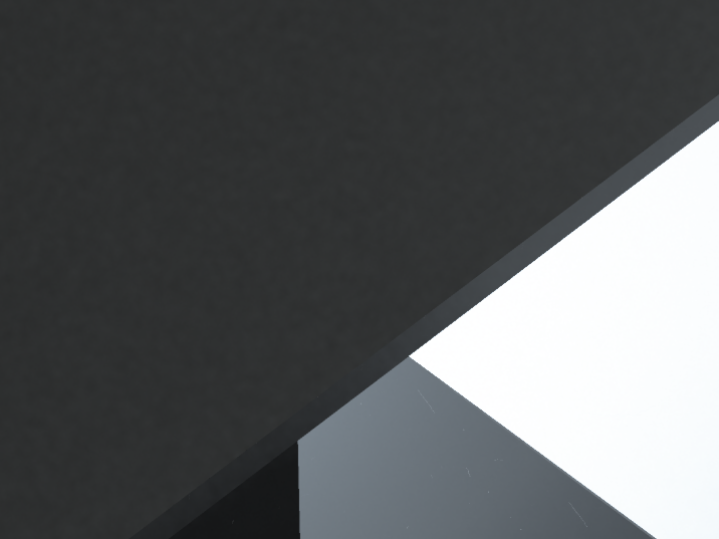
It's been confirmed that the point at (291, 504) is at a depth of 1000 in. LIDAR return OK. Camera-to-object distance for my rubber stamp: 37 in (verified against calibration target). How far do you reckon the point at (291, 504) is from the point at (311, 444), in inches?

2.9 in

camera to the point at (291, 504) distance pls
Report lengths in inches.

Roughly 30 in. The 1000 in figure must have the wrong number or unit.

